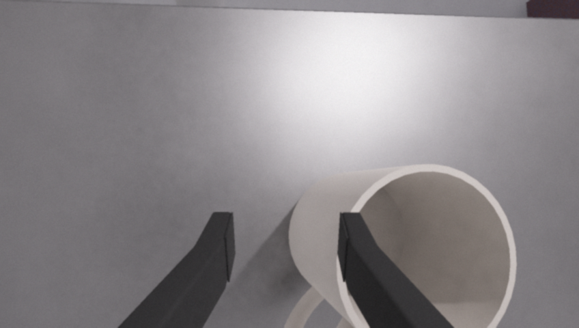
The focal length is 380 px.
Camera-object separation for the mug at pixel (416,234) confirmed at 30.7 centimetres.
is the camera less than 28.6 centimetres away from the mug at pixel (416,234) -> No
